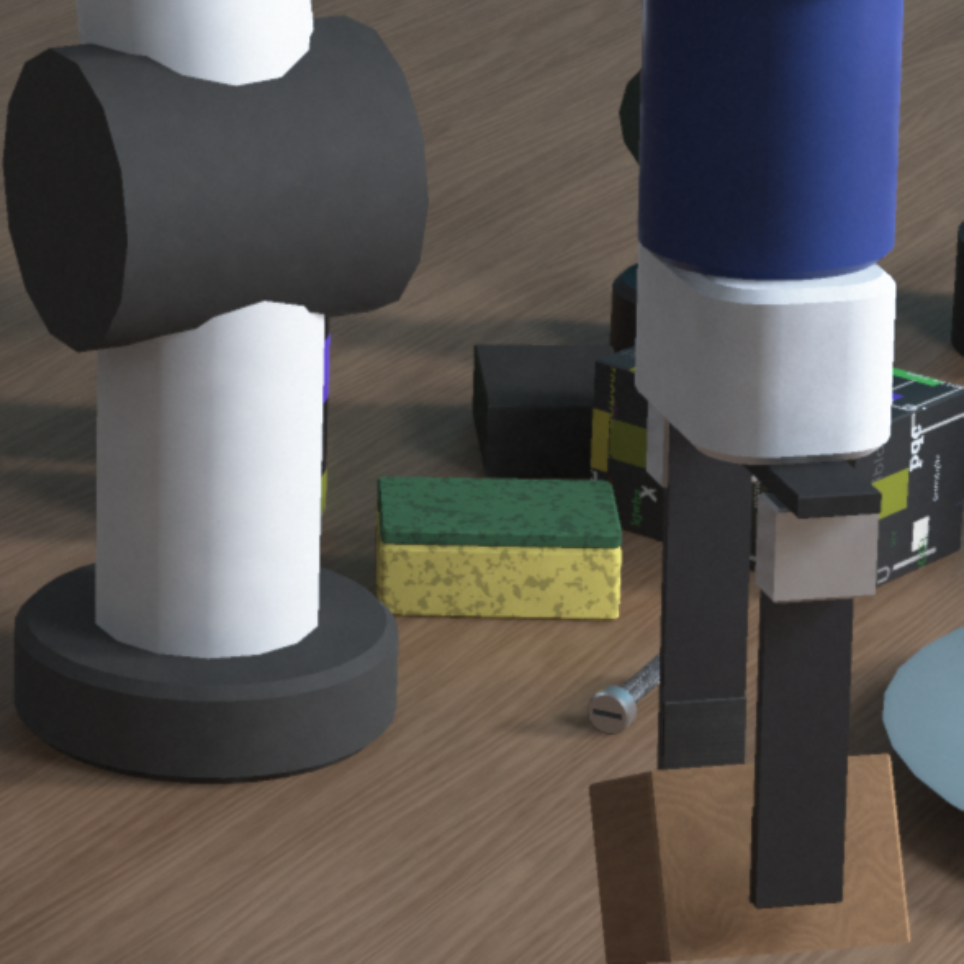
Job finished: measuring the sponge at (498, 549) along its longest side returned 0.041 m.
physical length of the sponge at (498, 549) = 0.041 m.
